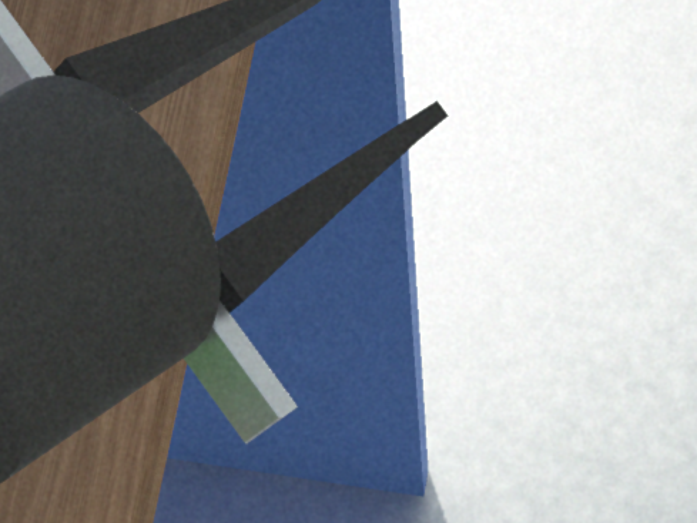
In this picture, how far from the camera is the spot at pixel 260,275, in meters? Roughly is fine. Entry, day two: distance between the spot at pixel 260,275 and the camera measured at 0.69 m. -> 0.69 m
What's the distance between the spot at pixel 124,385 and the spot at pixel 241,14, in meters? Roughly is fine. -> about 0.13 m
